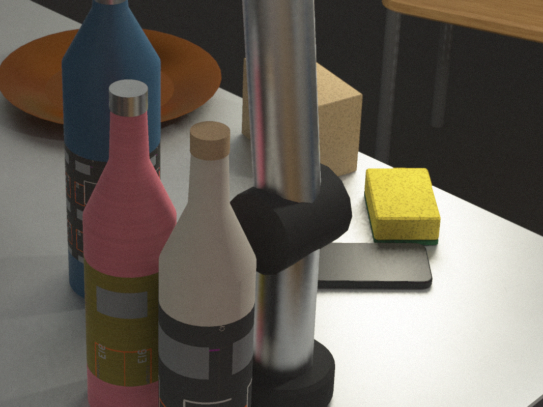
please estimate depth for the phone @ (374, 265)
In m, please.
1.6 m
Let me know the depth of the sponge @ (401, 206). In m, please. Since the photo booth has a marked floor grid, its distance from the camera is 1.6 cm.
1.6 cm can't be right. It looks like about 1.6 m.
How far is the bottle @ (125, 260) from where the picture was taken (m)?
1.3 m
